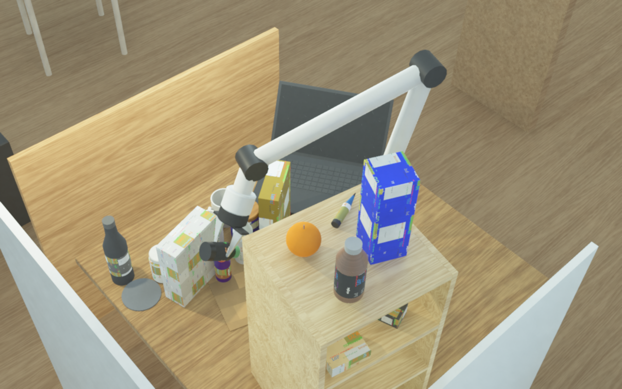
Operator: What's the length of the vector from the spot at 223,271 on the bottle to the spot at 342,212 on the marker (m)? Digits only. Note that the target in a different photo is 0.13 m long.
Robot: 0.59
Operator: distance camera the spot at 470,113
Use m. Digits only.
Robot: 3.5
